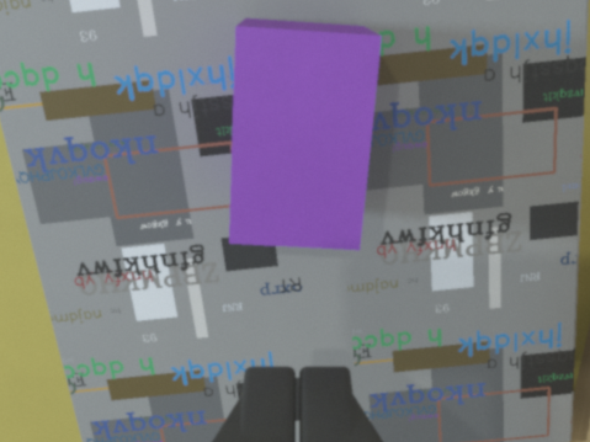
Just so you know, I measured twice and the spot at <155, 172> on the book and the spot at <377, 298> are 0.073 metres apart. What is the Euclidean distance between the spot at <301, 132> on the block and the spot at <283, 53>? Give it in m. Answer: 0.017 metres
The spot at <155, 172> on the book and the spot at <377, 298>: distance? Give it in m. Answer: 0.073 metres
